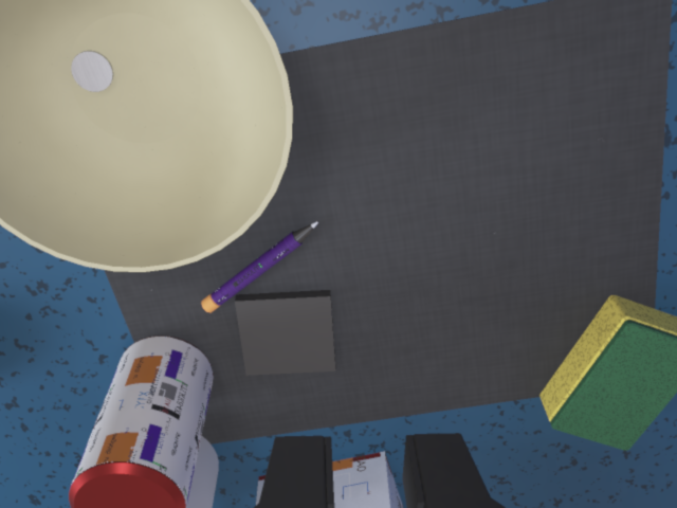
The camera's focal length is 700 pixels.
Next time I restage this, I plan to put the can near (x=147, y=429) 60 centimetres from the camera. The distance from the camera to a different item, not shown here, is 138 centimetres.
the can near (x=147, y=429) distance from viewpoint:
40 centimetres
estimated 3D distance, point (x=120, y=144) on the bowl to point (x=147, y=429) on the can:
17 centimetres
